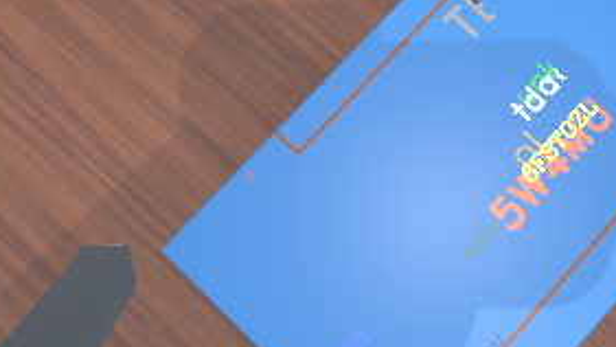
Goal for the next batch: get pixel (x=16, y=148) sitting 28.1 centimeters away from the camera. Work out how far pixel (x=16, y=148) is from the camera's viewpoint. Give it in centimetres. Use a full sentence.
The depth at pixel (x=16, y=148) is 25.9 centimeters.
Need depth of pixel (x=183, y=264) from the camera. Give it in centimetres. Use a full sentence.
The distance from the camera to pixel (x=183, y=264) is 18.6 centimeters.
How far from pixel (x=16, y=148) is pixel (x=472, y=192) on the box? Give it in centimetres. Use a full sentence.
Measured point to point, pixel (x=472, y=192) on the box and pixel (x=16, y=148) are 16.7 centimeters apart.
